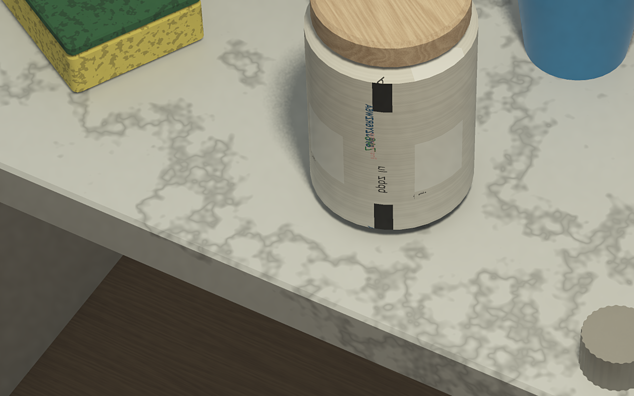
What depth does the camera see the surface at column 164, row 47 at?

~1190 millimeters

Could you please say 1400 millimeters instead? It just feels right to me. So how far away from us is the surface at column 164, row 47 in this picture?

~1190 millimeters

